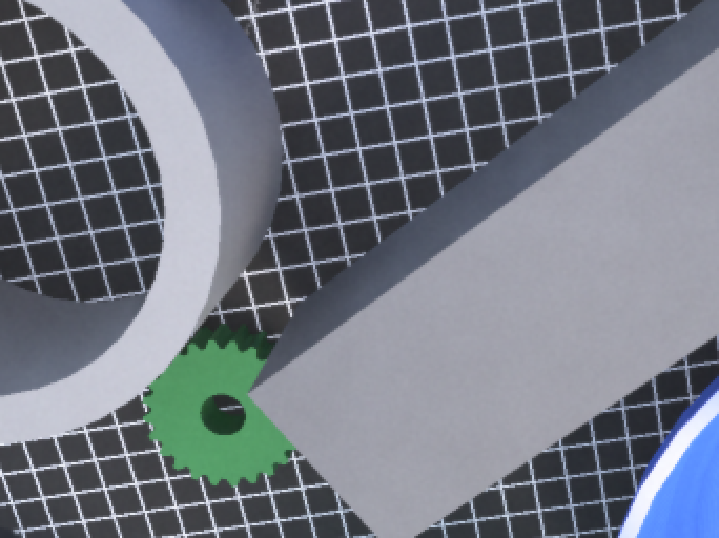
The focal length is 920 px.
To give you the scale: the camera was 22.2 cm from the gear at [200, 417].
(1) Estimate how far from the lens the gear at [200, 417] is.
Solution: 22.2 cm.
